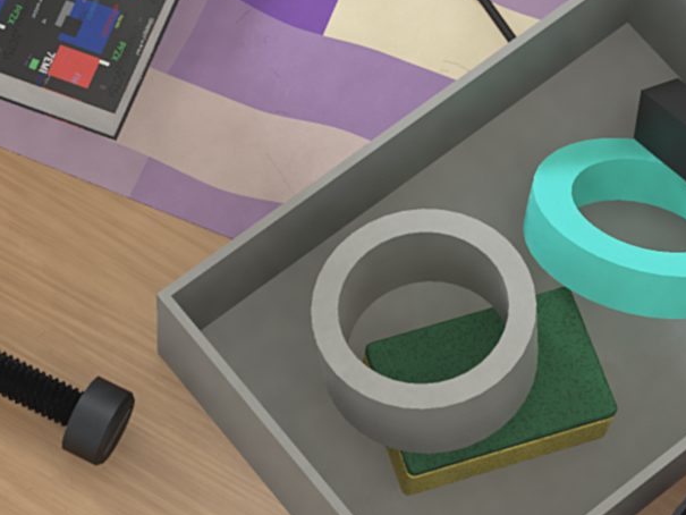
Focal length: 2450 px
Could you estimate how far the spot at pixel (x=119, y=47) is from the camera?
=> Roughly 119 cm.
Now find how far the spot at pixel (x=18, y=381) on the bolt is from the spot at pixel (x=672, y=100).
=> Around 33.7 cm, point to point.
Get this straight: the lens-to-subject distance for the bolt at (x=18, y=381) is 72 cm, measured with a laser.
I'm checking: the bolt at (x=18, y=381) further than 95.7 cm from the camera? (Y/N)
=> N.
